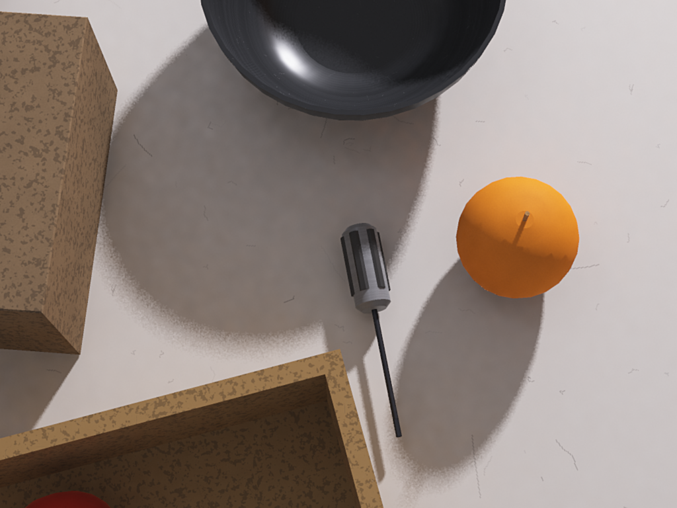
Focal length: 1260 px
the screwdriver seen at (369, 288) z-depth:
70.8 centimeters
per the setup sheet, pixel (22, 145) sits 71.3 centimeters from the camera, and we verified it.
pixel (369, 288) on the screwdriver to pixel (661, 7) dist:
28.4 centimeters
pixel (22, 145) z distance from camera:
71.3 centimeters
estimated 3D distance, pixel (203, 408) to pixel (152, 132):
21.5 centimeters
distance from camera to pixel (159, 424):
70.4 centimeters
